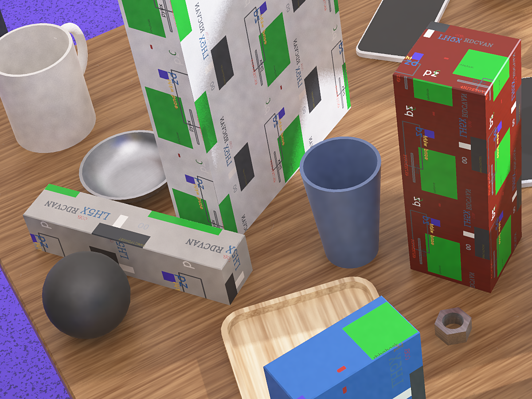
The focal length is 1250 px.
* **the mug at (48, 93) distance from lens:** 118 cm
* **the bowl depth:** 118.8 cm
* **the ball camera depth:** 99.4 cm
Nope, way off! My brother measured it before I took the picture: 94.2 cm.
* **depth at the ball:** 94.2 cm
